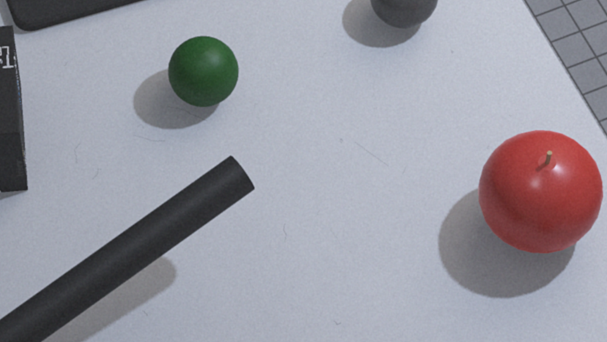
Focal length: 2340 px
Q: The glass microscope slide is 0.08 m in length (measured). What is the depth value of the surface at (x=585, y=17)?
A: It's 2.35 m away.
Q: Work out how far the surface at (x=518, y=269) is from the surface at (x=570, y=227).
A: Roughly 0.05 m.
